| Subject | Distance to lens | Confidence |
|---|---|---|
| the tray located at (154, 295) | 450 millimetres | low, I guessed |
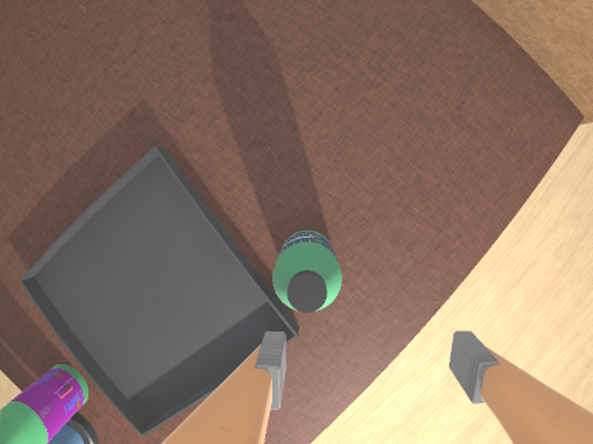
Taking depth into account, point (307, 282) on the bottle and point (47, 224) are 370 millimetres apart.
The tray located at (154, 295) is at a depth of 454 millimetres.
